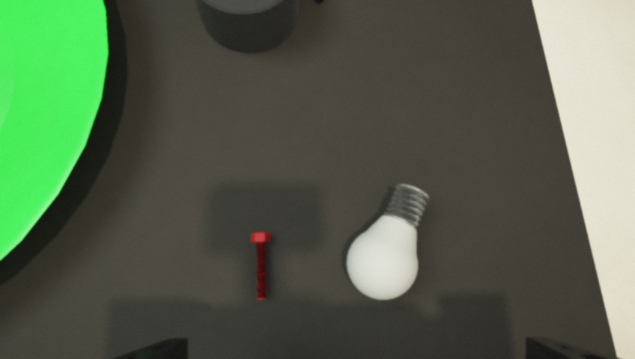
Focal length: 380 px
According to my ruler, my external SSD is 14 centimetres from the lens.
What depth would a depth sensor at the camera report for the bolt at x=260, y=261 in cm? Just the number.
14.3
